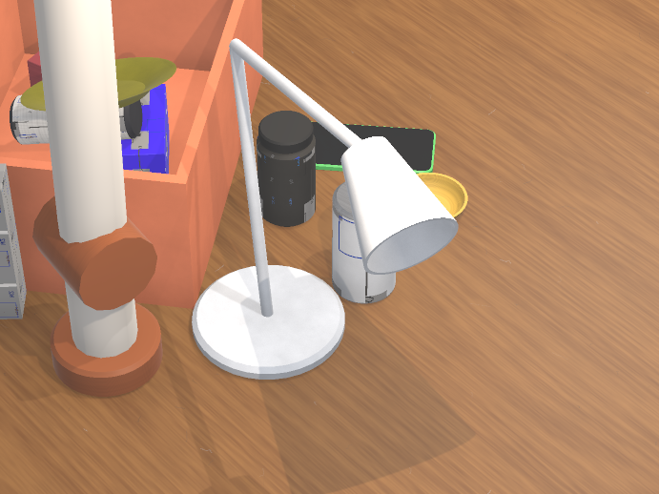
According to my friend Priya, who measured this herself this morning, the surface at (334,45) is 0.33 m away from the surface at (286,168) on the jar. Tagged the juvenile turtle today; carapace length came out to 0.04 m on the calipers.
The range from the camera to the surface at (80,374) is 1.65 m.
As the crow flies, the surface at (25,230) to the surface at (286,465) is 0.35 m.
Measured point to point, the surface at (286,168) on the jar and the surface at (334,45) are 0.33 m apart.
